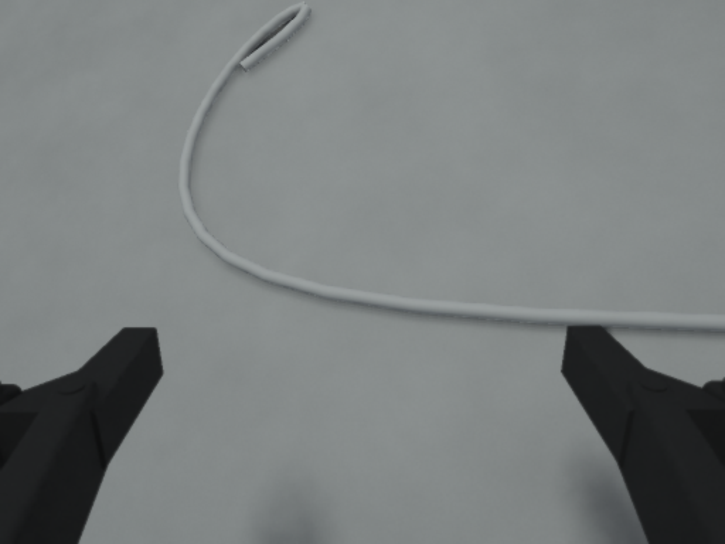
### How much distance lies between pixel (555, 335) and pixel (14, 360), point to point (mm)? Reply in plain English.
The vector from pixel (555, 335) to pixel (14, 360) has a length of 234 millimetres.

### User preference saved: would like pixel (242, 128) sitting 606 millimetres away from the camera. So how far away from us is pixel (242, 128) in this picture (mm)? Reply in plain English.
The camera is separated from pixel (242, 128) by 282 millimetres.

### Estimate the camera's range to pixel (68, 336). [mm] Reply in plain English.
The distance between the lens and pixel (68, 336) is 258 millimetres.

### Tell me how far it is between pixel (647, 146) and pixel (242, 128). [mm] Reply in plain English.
From pixel (647, 146) to pixel (242, 128) it is 181 millimetres.

